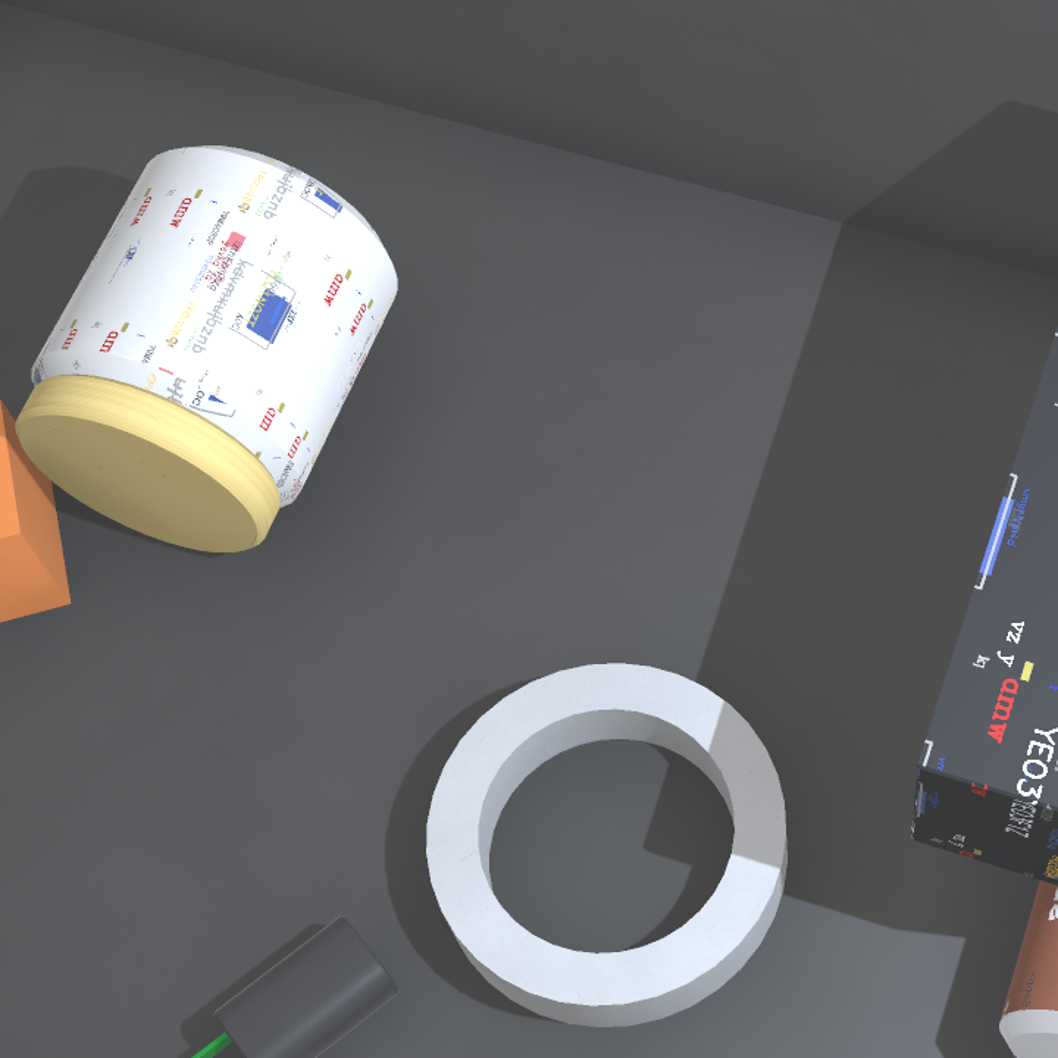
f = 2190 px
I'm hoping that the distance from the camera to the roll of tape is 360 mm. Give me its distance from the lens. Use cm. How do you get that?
True size ≈ 10.6 cm
Opposite edges: (426, 855), (784, 835)
Apparent size = √((784 − 426)² + (855 − 835)²) = 359 px
Depth = focal length × true size ÷ apparent size = 2190 × 10.6 ÷ 359 = 64.7 cm
